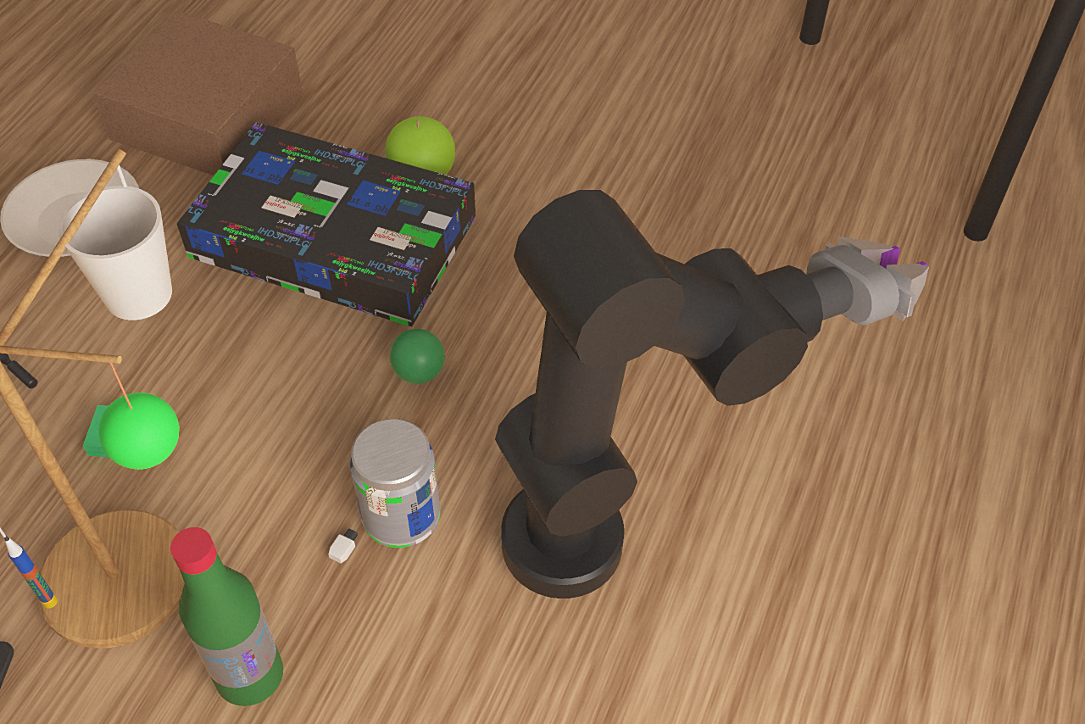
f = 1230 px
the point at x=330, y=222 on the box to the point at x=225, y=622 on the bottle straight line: 52.5 centimeters
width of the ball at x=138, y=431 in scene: 5.5 centimeters
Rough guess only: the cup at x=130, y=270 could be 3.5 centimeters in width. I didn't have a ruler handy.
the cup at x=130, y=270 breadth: 6.7 centimeters
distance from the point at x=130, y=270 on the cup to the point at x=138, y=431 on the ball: 11.9 centimeters
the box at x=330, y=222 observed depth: 133.8 centimeters
